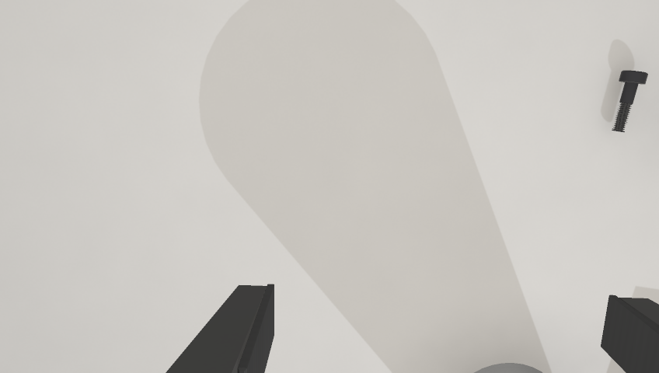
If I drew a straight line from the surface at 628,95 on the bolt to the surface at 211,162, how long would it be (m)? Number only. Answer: 0.174
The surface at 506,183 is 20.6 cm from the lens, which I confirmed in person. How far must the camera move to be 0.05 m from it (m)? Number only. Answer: 0.156
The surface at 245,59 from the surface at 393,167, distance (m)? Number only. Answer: 0.076
